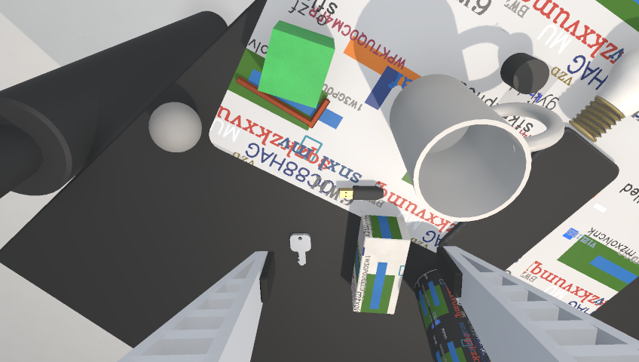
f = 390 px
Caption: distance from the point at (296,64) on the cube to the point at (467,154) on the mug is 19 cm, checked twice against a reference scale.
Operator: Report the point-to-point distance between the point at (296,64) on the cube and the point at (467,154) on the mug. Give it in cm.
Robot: 19 cm
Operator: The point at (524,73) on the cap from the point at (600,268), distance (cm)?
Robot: 31 cm
